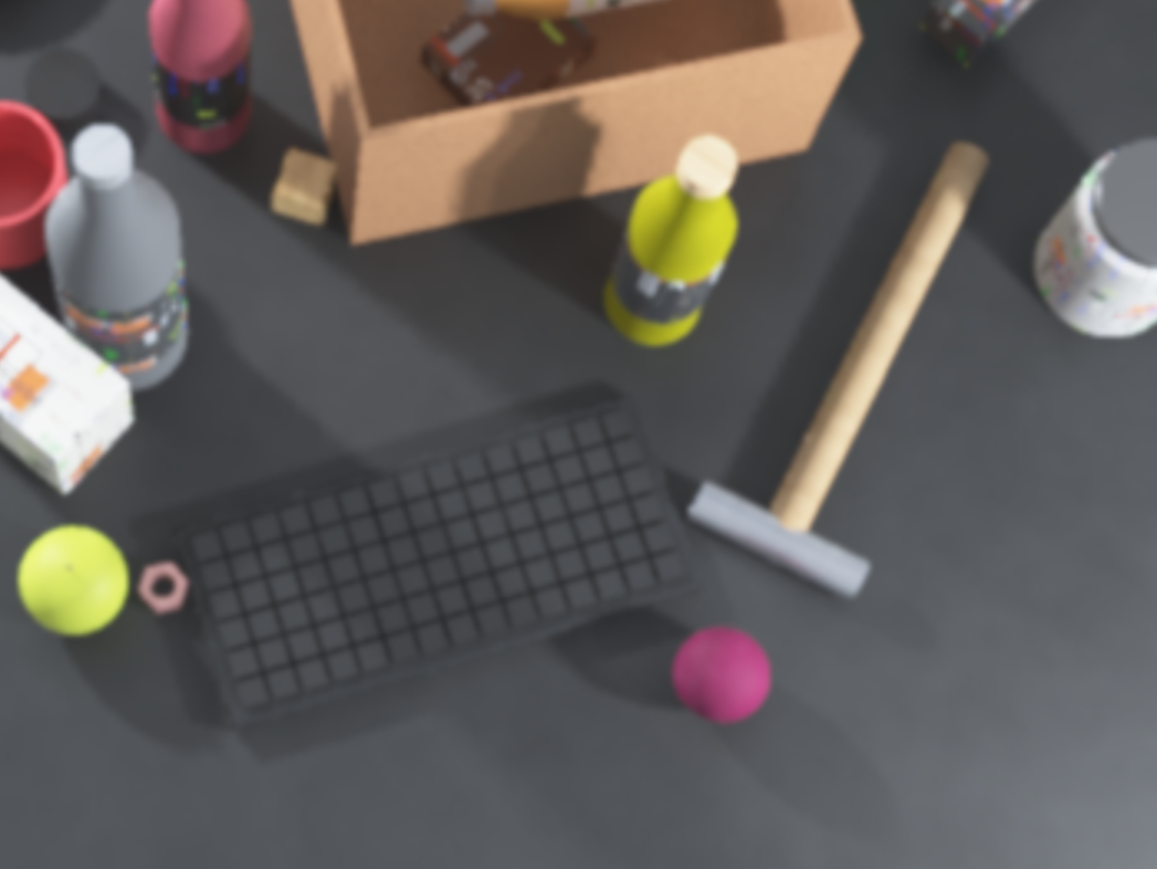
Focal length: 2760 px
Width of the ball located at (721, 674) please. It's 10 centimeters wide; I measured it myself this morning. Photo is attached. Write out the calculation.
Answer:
True size ≈ 10.0 cm (given)
No estimate is needed, so the answer is 10.0 cm.
